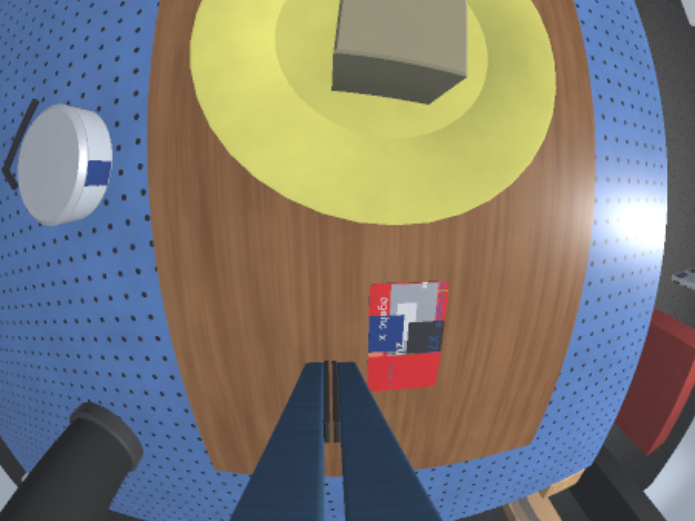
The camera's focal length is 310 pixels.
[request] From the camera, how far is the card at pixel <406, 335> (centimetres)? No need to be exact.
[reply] 21 cm
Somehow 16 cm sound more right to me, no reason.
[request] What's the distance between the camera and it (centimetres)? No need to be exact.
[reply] 21 cm
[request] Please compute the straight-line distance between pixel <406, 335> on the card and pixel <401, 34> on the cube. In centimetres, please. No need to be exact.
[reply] 18 cm
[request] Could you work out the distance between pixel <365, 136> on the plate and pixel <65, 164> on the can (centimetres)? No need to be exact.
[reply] 19 cm
